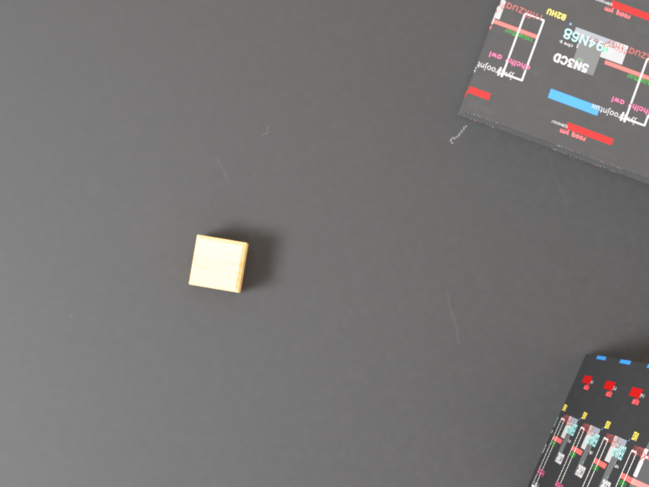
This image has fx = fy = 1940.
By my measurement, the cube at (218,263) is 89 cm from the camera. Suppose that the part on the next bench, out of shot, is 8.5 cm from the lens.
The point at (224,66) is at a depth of 91.6 cm.
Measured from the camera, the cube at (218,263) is 89 cm away.
